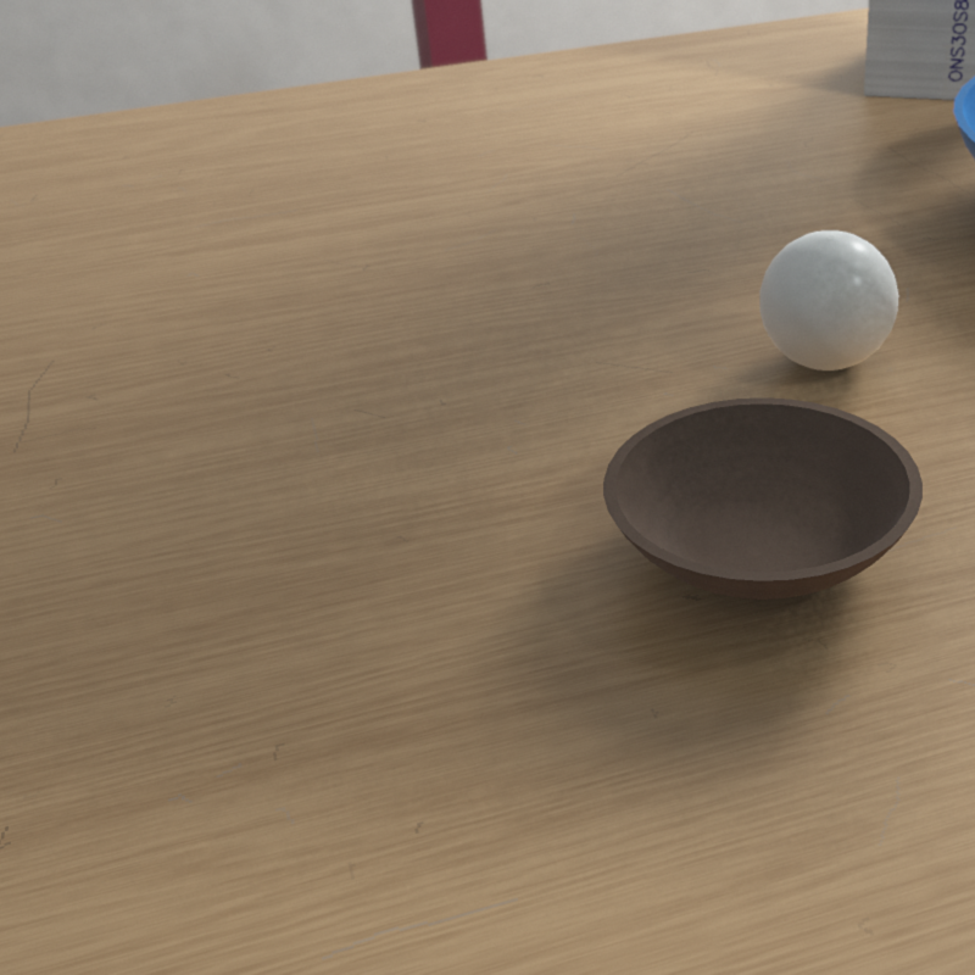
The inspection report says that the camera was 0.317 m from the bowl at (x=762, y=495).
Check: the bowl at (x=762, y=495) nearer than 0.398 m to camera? yes
